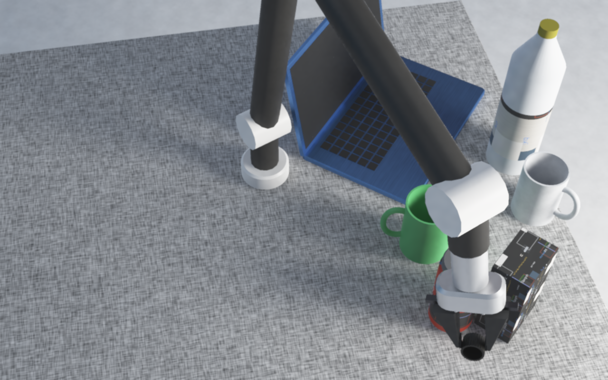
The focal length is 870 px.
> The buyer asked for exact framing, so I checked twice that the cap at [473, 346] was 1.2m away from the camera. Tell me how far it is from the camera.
1.2m
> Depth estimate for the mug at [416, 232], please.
About 1.419m
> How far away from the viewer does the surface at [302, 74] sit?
About 1.521m
